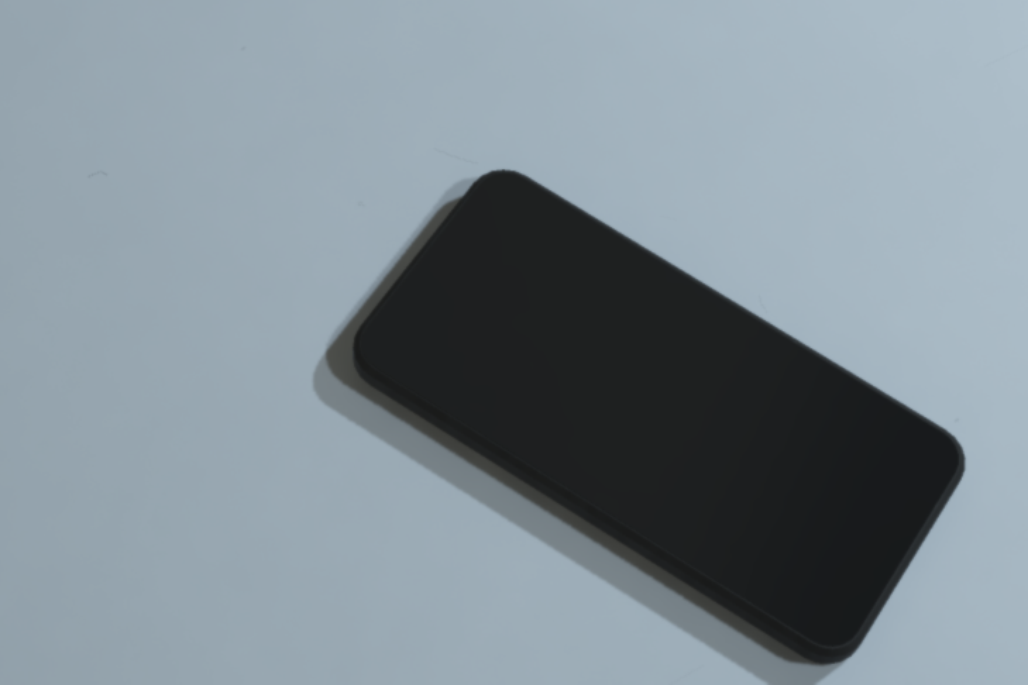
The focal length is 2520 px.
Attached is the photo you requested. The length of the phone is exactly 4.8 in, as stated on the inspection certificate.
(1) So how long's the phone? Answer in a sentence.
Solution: Along its longest axis, the phone measures 4.8 in.
